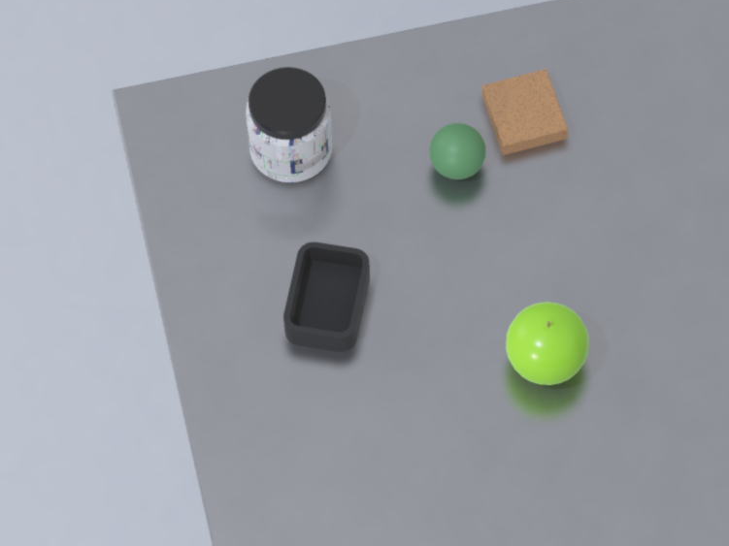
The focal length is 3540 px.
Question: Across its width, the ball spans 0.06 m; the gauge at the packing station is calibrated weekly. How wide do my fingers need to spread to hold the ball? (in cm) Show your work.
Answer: Actual size = 6.0 cm (as stated)
No estimate is needed, so the answer is 6.0 cm.
